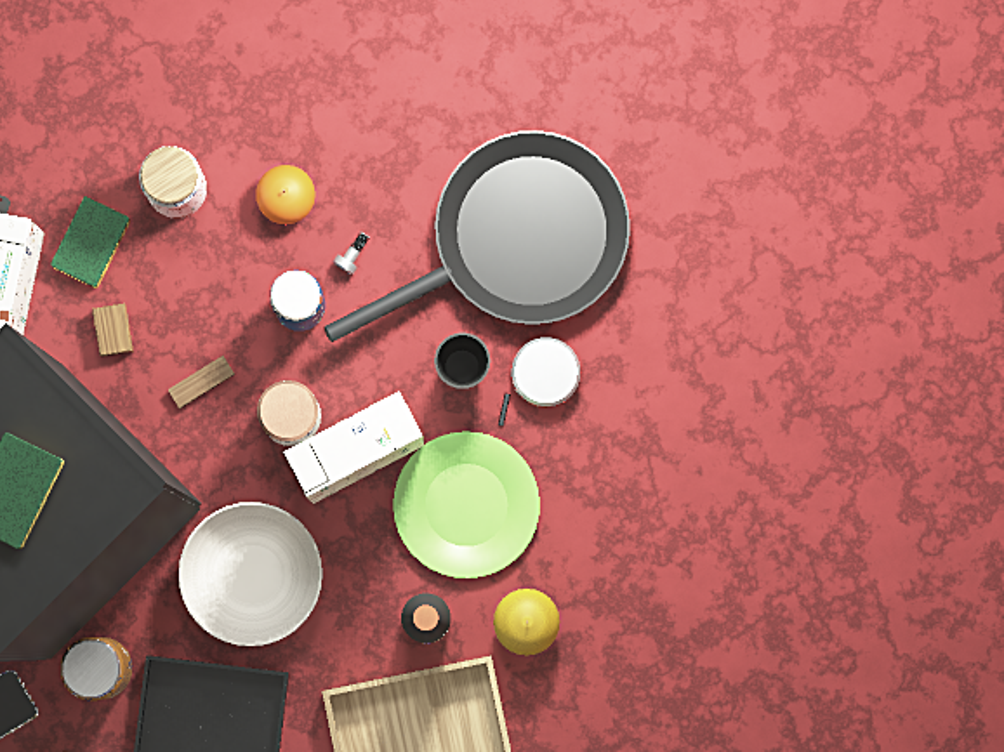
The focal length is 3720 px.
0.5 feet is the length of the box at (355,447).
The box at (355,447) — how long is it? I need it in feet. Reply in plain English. Using the given value, 0.5 feet.
